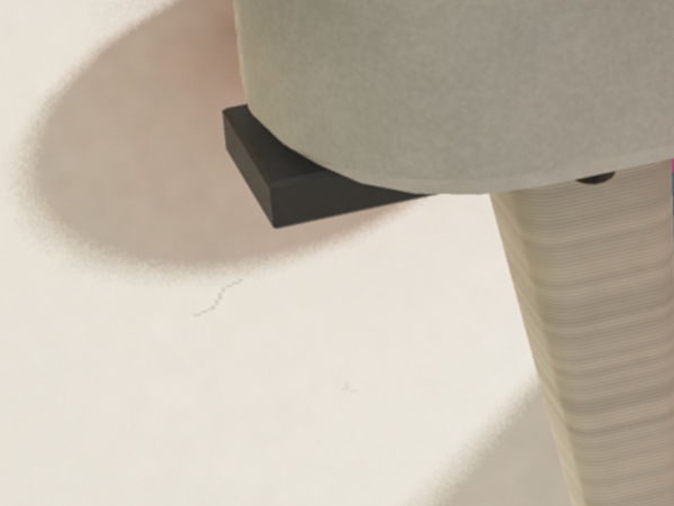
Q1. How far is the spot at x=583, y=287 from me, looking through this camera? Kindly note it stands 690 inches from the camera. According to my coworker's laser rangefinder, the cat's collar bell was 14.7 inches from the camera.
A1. About 21.2 inches, going by the photo. Is 690 inches a typo?

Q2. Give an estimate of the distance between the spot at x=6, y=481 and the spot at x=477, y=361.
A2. around 3.7 inches

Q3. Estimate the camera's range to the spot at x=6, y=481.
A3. around 34.6 inches

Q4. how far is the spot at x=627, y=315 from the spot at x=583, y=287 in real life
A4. around 0.3 inches

